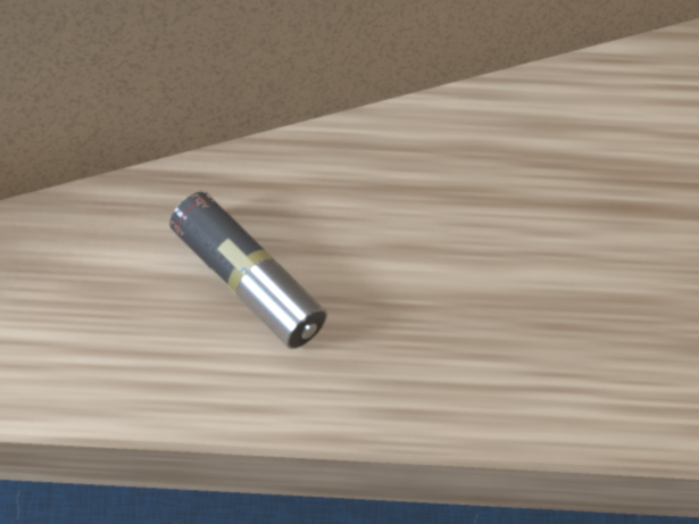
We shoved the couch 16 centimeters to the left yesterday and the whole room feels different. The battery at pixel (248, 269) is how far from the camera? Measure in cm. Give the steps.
Actual size ≈ 1.7 cm
Opposite edges: (229, 287), (265, 251)
Size in pixels = √((265 − 229)² + (287 − 251)²) = 51 px
Focal length ≈ 1860 px
Depth = focal length × actual size / size in pixels = 1860 × 1.7 / 51 = 62.0 cm
